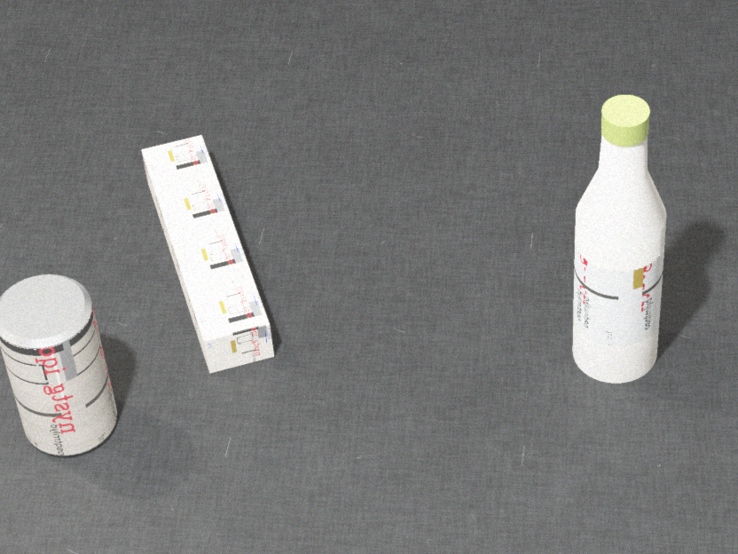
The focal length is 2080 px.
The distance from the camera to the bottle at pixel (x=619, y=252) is 1.37 m.
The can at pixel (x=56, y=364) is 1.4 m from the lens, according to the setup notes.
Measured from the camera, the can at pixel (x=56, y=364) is 1.4 m away.
